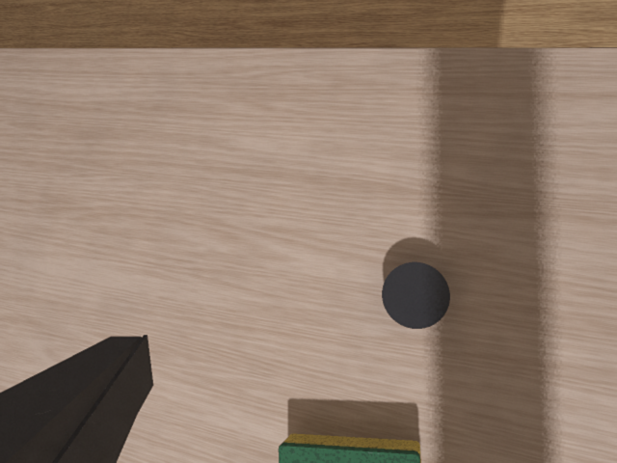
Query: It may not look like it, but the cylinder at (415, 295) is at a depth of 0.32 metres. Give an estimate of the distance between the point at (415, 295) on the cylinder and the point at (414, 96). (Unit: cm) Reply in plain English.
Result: From the point at (415, 295) on the cylinder to the point at (414, 96) it is 17.5cm.
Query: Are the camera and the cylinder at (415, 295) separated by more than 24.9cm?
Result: yes
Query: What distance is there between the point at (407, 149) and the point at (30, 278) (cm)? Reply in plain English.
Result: A string stretched from the point at (407, 149) to the point at (30, 278) would measure 40.7cm.
